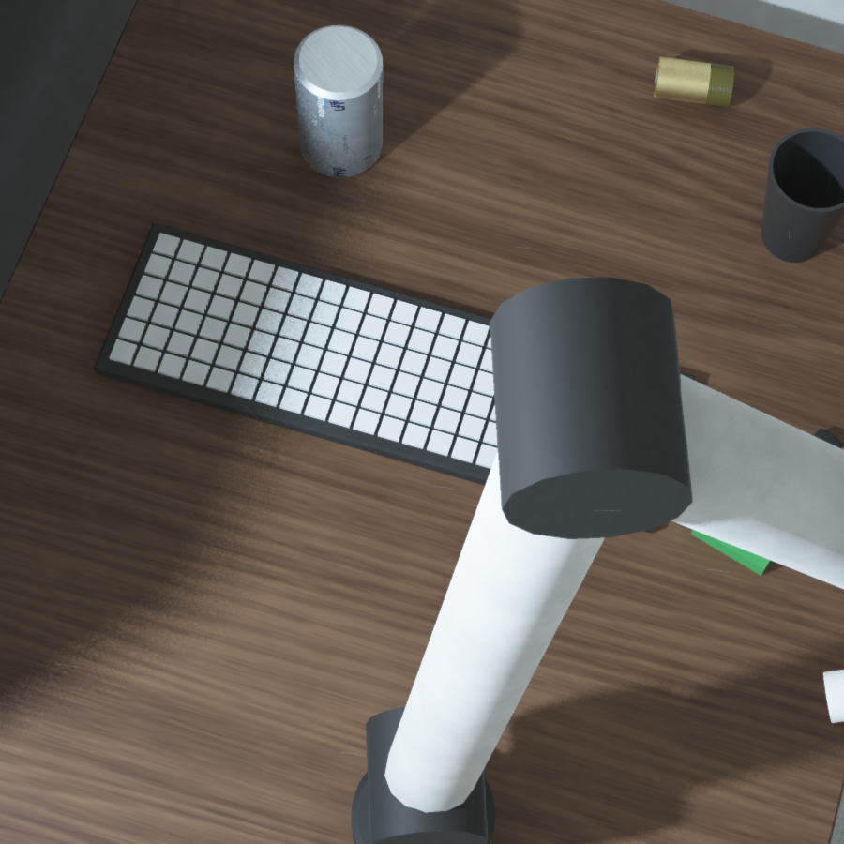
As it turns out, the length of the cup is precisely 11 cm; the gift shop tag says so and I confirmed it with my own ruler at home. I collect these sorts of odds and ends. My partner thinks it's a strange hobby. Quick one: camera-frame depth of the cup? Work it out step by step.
True span ≈ 11.0 cm (given)
Opposite edges: (765, 245), (839, 135)
Span in the image = √((839 - 765)² + (245 - 135)²) = 133 px
Focal length ≈ 2160 px
Distance = focal length × true span / span in the image = 2160 × 11.0 / 133 = 178.6 cm
